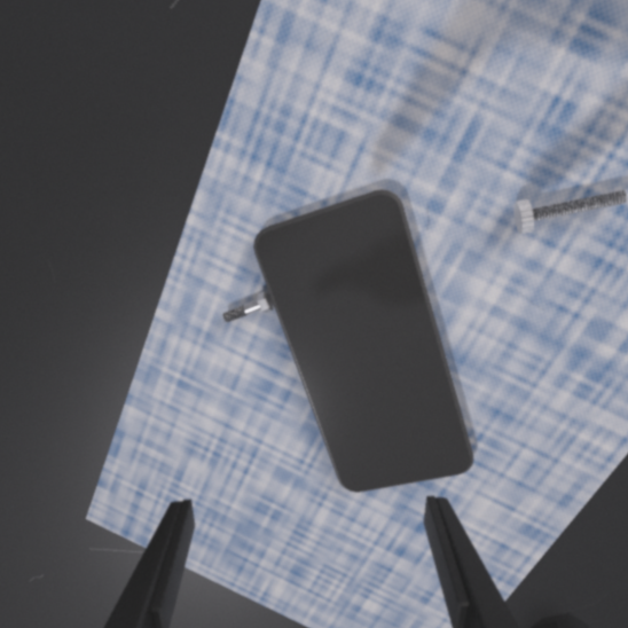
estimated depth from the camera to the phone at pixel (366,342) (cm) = 24
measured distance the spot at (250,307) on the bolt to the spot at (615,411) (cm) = 19
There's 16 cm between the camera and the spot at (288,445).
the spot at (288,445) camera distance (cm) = 16
